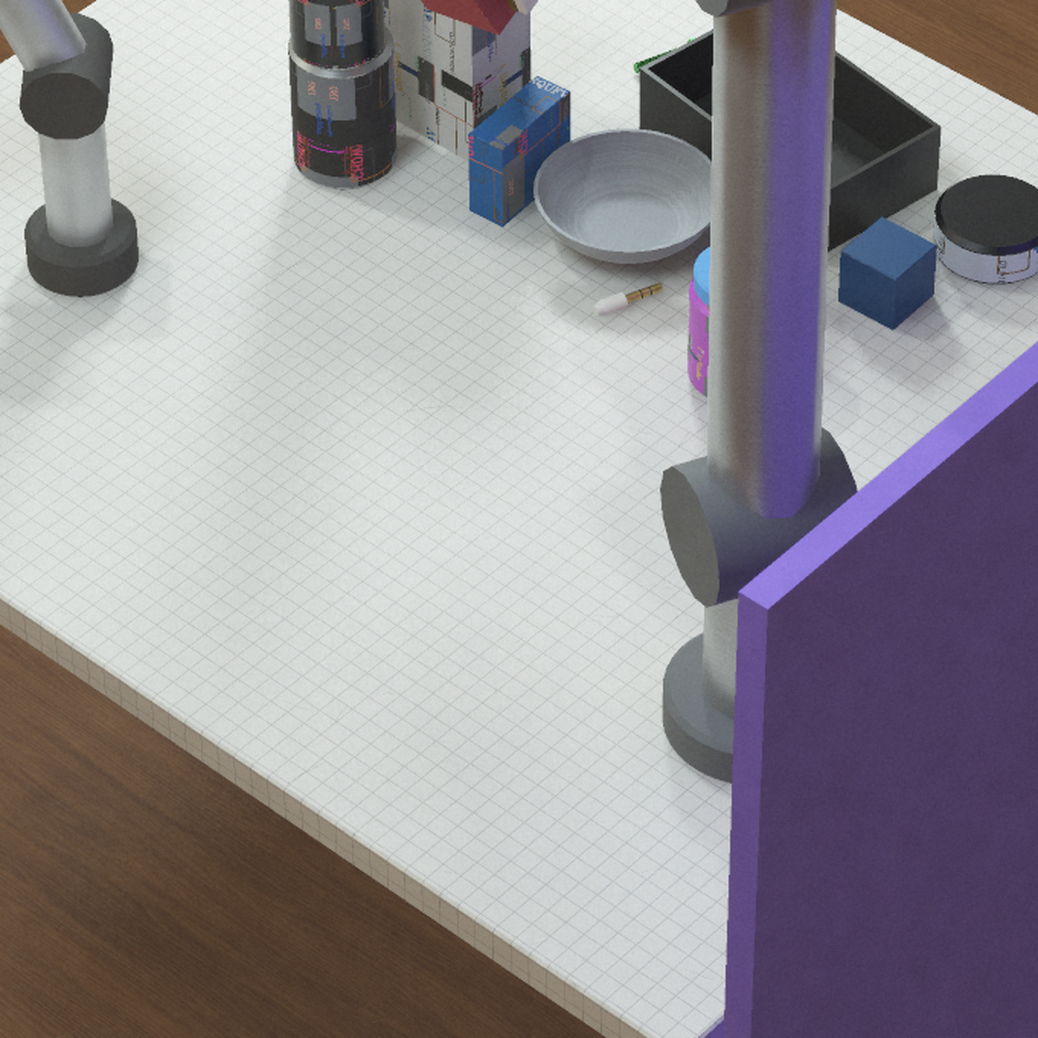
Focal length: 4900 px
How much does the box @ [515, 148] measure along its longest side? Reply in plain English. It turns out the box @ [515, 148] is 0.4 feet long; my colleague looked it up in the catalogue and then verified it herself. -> It's 0.4 feet long.
